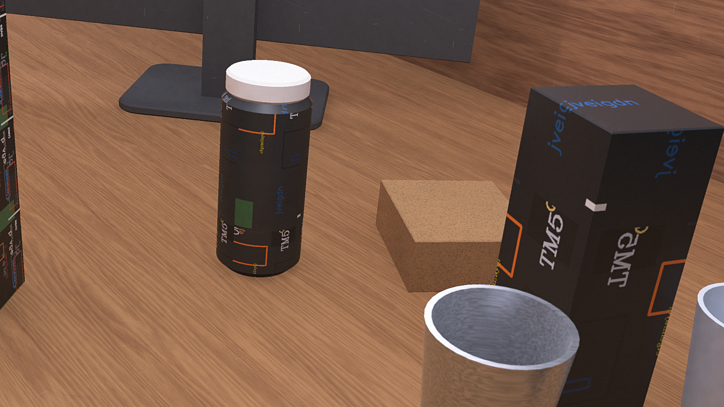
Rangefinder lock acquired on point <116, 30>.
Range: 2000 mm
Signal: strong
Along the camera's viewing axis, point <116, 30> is 2000 mm out.
